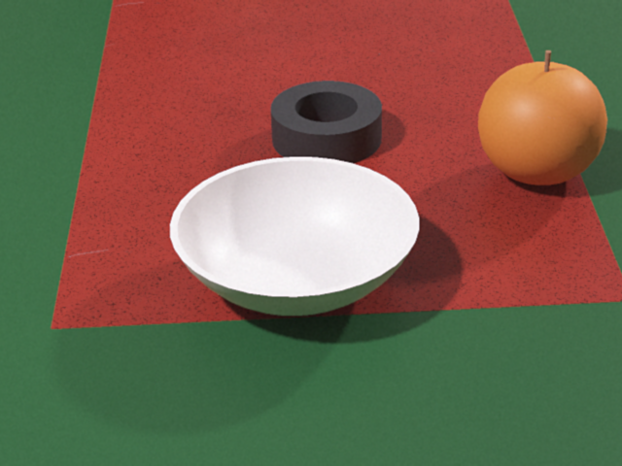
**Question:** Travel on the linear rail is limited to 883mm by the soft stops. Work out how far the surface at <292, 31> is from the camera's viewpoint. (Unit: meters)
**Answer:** About 0.776 metres.

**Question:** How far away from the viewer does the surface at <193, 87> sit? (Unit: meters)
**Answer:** The camera is 0.72 metres from the surface at <193, 87>.

